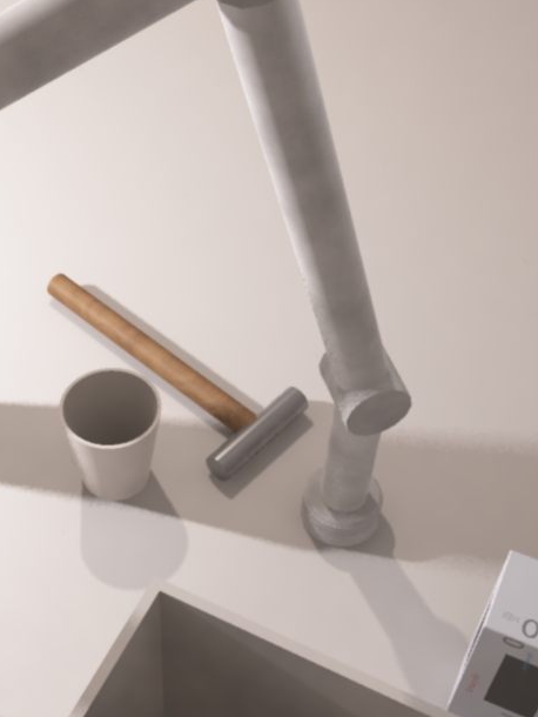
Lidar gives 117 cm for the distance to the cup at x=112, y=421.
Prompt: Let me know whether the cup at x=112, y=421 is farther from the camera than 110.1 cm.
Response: yes

